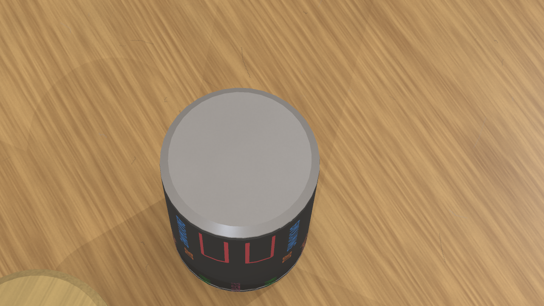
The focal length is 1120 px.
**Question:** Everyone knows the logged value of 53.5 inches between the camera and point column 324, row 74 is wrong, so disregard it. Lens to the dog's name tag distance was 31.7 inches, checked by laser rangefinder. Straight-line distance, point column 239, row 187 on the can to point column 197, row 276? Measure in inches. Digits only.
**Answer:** 4.2

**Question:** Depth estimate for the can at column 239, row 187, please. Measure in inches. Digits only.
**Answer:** 20.1

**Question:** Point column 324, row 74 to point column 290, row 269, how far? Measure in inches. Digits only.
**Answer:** 4.8

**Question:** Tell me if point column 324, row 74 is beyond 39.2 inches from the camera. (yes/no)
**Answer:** no

